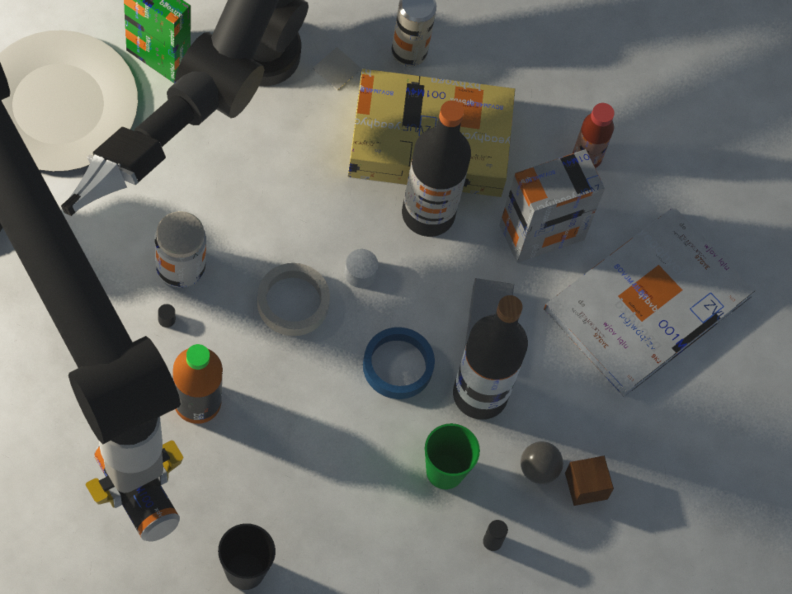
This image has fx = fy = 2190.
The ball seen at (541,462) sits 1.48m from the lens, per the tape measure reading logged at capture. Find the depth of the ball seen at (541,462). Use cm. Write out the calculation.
Distance from the camera = 148.0 cm (your figure)
No estimate is needed, so the answer is 148.0 cm.
